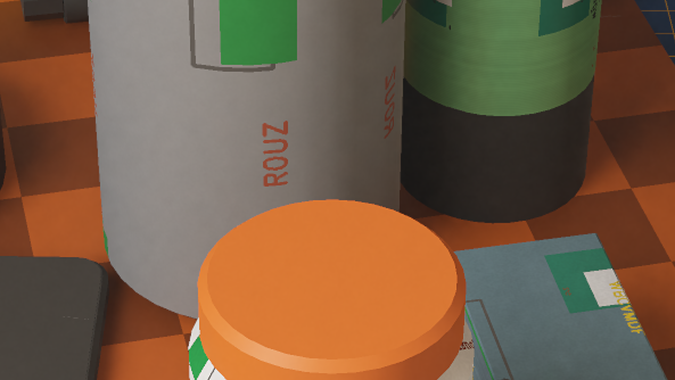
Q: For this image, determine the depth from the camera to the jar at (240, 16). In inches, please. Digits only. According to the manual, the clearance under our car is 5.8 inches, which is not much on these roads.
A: 23
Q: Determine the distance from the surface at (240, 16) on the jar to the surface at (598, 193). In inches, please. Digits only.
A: 6.6
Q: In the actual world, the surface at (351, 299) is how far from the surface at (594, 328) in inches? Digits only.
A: 5.3
